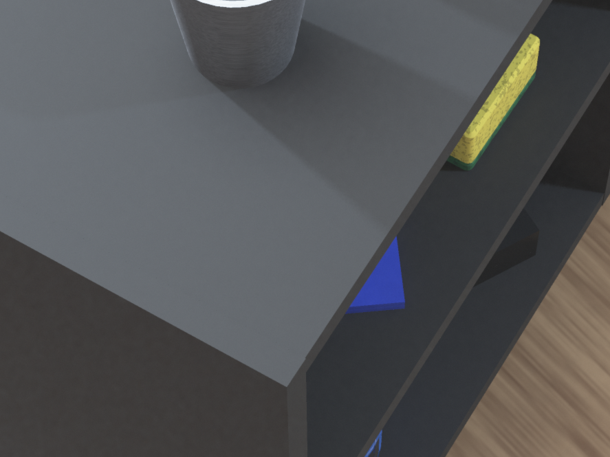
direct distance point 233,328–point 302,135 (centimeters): 9.3
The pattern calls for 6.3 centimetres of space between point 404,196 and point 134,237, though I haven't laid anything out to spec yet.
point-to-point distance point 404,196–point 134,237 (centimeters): 11.1
